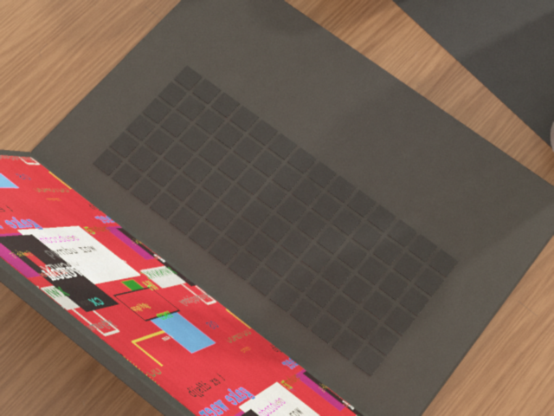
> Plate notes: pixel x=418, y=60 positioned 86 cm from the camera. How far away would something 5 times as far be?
Going by the figure you gave, it's 430 cm.
